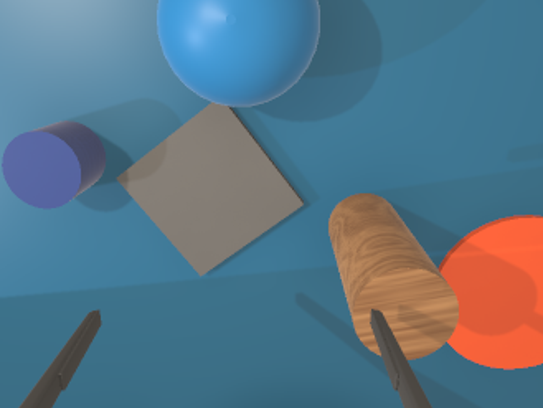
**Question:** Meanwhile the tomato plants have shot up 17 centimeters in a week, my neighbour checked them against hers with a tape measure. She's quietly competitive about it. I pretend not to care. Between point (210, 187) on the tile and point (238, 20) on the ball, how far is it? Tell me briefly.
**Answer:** About 10.1 centimeters apart.

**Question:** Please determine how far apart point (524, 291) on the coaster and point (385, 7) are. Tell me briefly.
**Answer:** 16.8 centimeters or so.

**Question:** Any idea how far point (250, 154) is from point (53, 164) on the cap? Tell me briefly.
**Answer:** roughly 9.3 centimeters

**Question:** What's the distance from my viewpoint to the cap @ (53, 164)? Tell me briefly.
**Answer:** Close to 20.8 centimeters.

